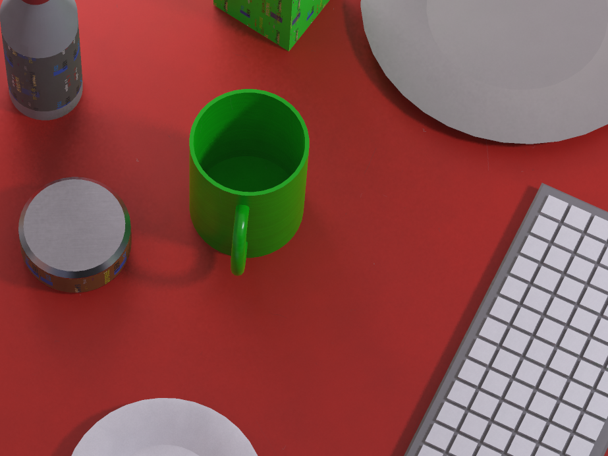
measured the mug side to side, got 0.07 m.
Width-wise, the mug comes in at 0.07 m.
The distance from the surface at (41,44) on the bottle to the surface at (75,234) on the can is 0.12 m.
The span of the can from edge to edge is 0.07 m.
